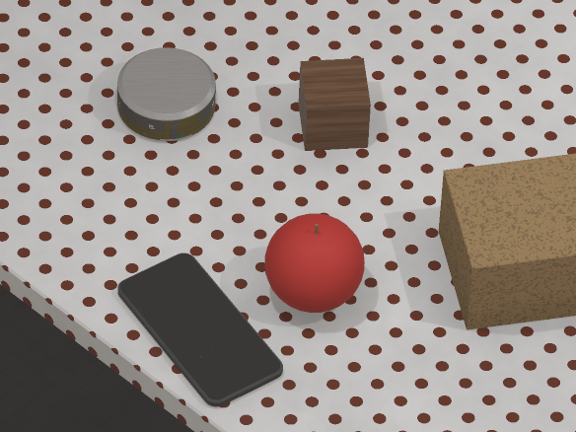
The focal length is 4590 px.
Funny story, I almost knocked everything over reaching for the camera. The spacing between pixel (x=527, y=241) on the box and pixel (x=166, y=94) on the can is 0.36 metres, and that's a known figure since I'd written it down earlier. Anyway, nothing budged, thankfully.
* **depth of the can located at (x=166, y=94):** 3.92 metres
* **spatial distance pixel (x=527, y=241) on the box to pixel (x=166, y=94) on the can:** 0.36 metres
